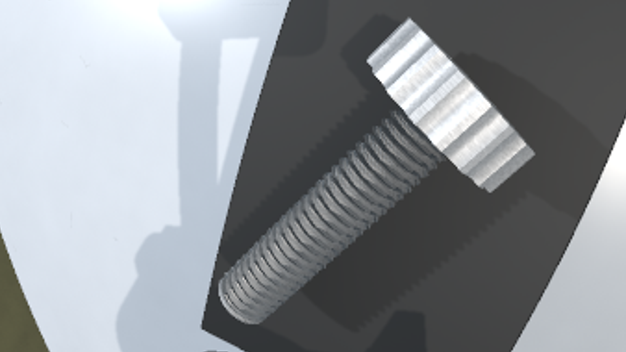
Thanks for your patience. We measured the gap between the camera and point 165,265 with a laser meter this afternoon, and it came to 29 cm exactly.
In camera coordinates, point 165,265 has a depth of 29 cm.
